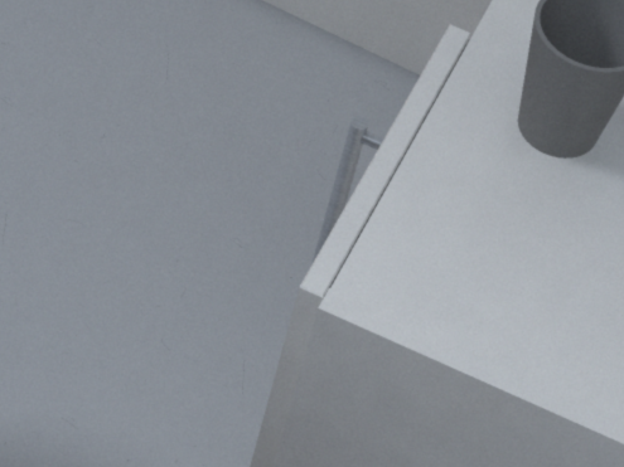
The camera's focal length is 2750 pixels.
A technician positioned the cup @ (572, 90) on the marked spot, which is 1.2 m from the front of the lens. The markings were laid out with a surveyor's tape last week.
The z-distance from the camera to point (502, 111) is 1.3 m.
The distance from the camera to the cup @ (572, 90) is 1.2 m.
